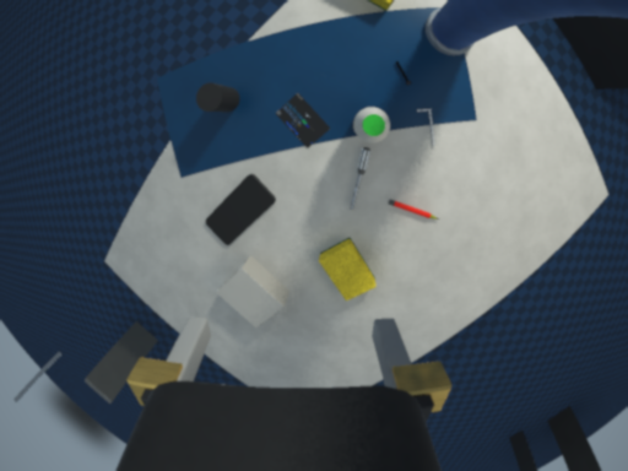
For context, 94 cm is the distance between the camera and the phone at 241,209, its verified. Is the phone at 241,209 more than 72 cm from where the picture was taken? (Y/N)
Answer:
Y
